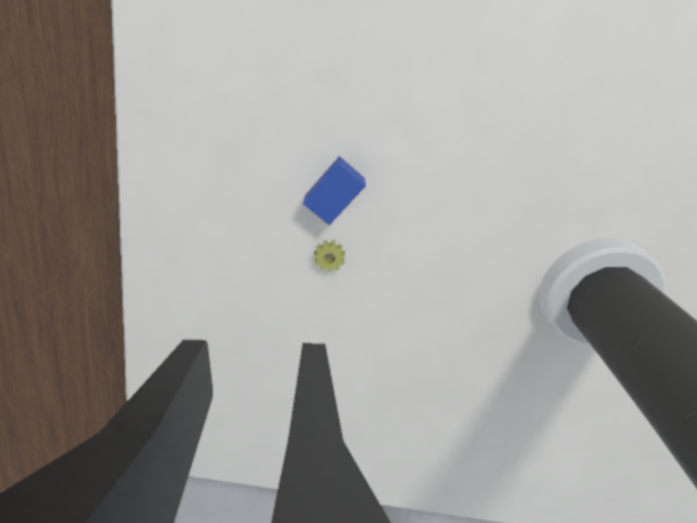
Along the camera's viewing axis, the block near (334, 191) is 33cm out.
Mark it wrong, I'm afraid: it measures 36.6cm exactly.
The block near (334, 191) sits 36.6cm from the camera.
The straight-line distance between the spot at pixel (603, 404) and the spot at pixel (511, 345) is 13.1cm.
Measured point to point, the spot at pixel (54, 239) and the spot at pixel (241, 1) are 136.3cm apart.
